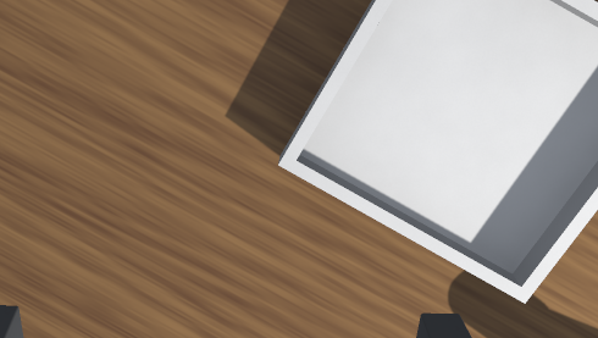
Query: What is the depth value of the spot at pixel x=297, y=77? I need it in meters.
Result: 0.346 metres
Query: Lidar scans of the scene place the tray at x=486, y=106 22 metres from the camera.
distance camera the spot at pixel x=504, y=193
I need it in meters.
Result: 0.357 metres
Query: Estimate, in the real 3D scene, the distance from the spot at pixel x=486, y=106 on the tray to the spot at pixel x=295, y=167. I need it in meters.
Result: 0.099 metres
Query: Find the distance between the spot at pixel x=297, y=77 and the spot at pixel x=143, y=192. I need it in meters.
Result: 0.105 metres
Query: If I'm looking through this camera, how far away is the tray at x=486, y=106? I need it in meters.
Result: 22 metres can't be right. It looks like about 0.346 metres.
